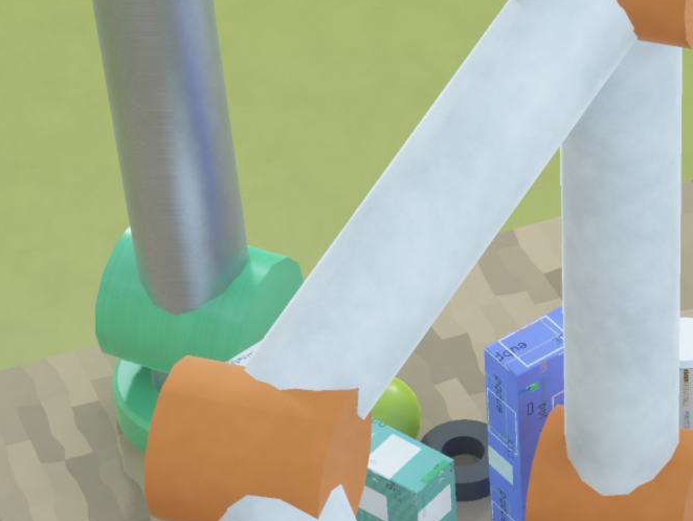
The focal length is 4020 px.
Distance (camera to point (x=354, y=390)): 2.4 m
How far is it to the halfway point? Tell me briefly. That would be 1.2 m.
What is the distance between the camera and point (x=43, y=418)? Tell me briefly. 3.07 m.
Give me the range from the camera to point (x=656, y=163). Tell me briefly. That's 2.55 m.
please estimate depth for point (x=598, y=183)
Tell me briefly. It's 2.56 m away.
